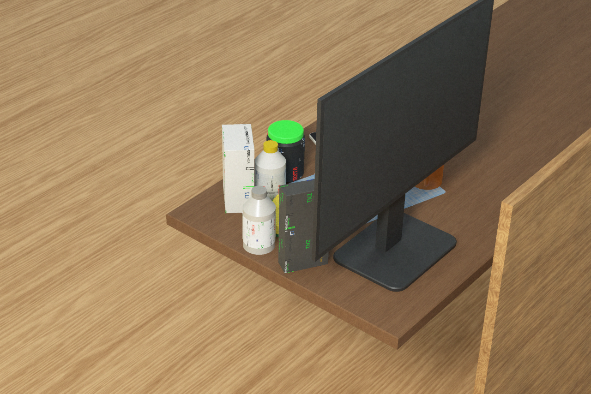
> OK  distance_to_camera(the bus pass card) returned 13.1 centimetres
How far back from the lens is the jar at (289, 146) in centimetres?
Approximately 247 cm
